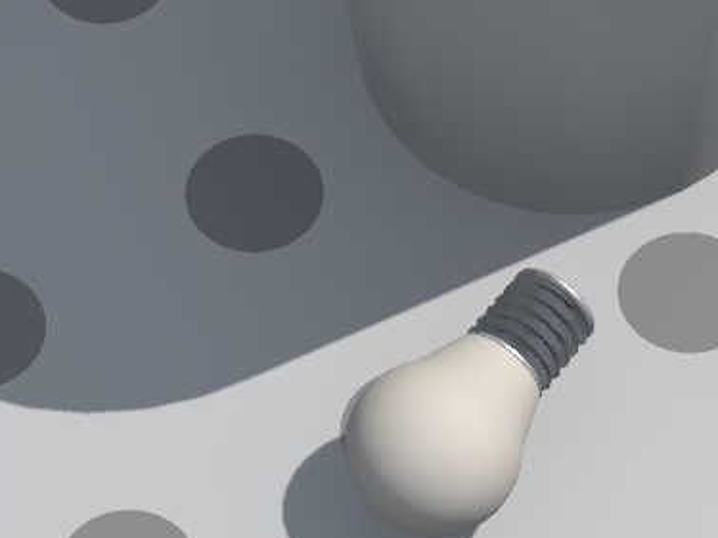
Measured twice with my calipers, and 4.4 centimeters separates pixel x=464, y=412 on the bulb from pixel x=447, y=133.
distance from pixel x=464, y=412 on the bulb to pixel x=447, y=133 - 4.4 centimeters
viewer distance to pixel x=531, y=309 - 64.6 centimeters
